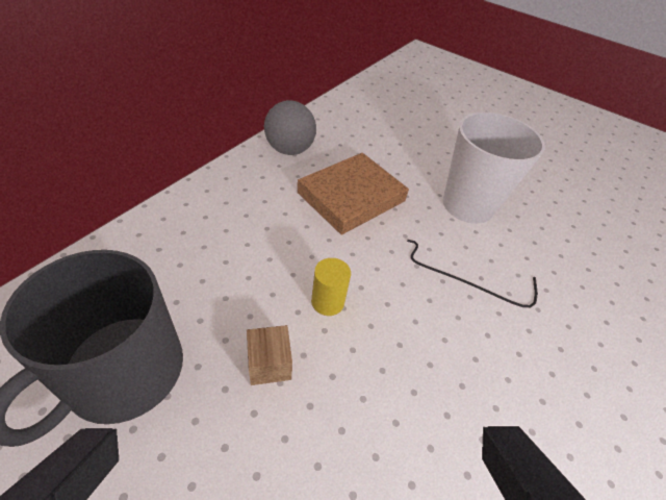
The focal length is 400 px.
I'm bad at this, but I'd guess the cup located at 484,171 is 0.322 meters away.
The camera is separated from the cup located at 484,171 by 0.417 meters.
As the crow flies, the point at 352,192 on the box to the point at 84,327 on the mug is 0.293 meters.
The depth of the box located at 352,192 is 0.465 meters.
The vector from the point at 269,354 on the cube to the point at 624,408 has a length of 0.309 meters.
